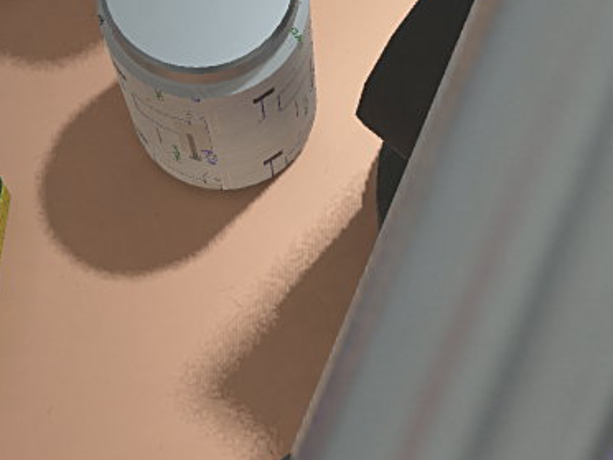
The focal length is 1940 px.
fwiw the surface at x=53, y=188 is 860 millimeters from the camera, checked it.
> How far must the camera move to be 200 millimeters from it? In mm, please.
660 millimeters
